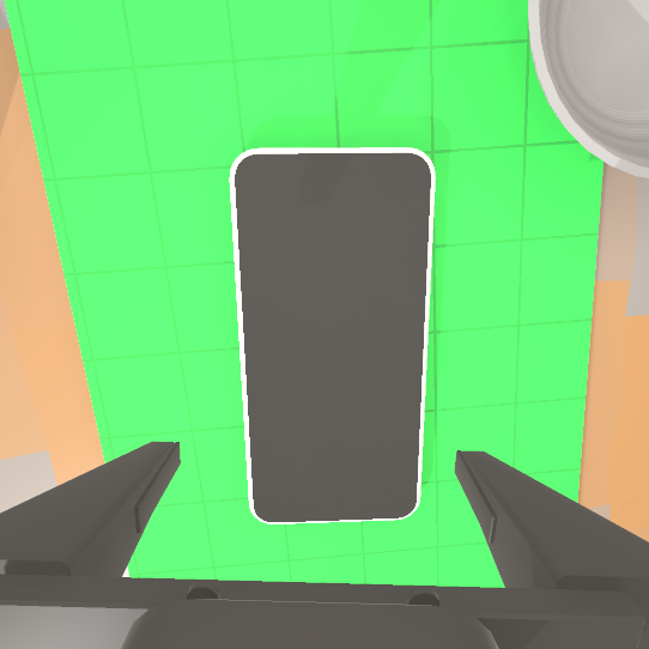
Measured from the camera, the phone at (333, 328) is 16.9 centimetres away.
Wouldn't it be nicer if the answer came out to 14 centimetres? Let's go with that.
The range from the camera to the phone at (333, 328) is 16.9 centimetres.
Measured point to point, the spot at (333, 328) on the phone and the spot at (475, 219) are 6.7 centimetres apart.
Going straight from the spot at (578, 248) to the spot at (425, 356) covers 7.2 centimetres.
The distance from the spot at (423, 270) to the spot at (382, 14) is 8.6 centimetres.
